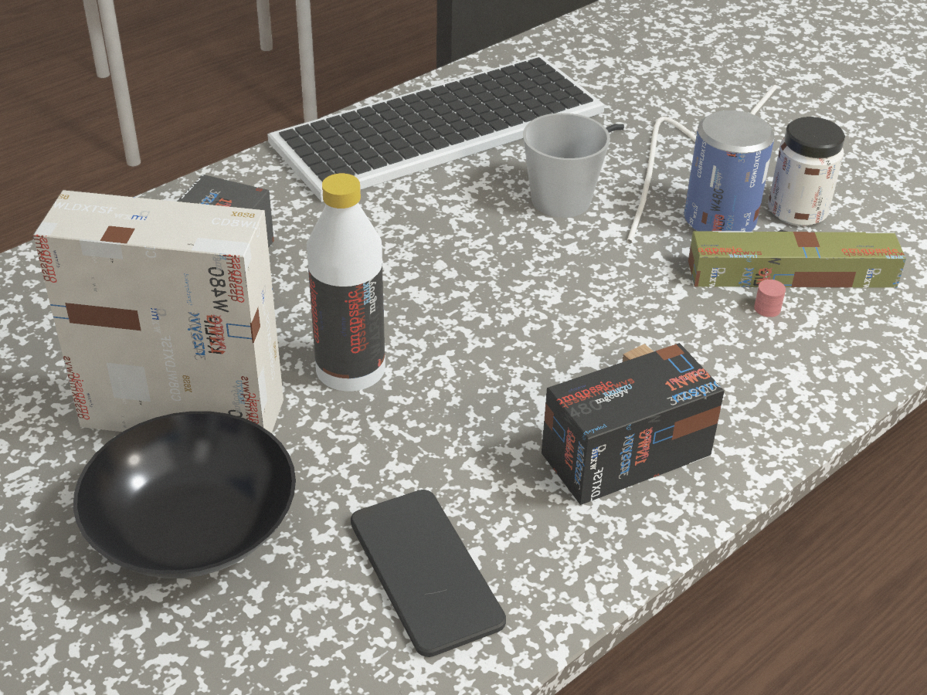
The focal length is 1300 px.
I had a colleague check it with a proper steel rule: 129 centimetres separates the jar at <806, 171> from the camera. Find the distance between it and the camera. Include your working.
Depth ≈ 129.0 cm (as stated)
So the depth is 129.0 cm.
